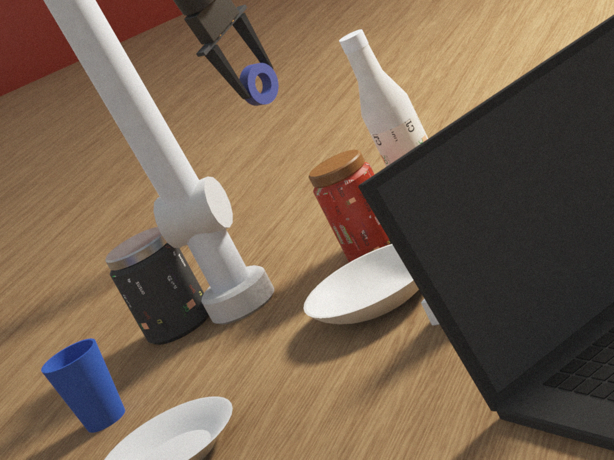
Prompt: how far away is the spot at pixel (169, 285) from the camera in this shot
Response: ~159 cm.

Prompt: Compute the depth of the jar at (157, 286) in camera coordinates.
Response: ~158 cm.

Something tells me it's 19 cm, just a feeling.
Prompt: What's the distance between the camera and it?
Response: ~158 cm.

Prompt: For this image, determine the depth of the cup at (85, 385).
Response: ~143 cm.

